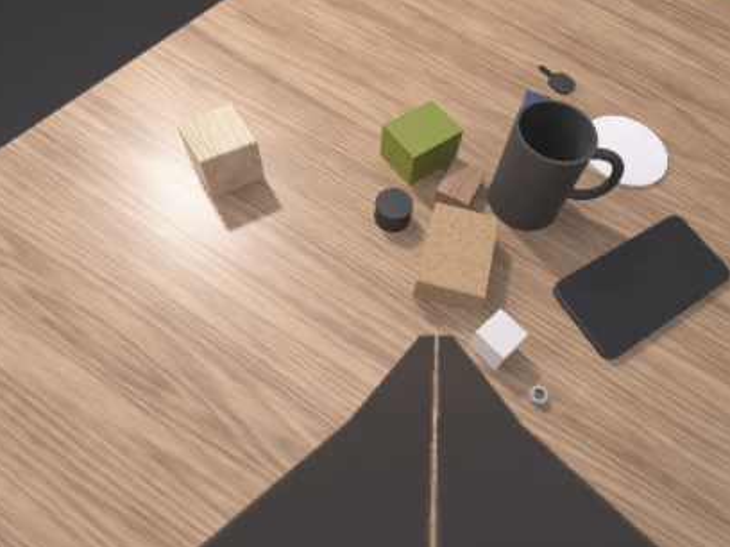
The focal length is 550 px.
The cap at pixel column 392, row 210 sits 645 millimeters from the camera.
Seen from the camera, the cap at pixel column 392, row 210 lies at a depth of 645 millimeters.
